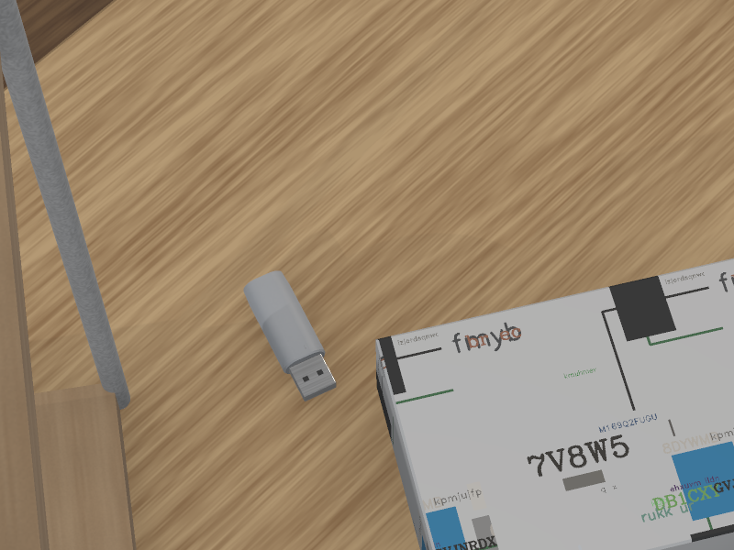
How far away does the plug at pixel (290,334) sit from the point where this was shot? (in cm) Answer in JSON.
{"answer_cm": 71.3}
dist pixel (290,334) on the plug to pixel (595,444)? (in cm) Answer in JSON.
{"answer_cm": 11.5}
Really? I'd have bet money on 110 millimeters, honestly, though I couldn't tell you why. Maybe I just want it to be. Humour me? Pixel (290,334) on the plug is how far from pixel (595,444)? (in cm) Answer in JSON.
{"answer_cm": 11.5}
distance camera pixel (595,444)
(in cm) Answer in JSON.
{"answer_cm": 66.2}
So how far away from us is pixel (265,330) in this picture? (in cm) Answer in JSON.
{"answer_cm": 71.6}
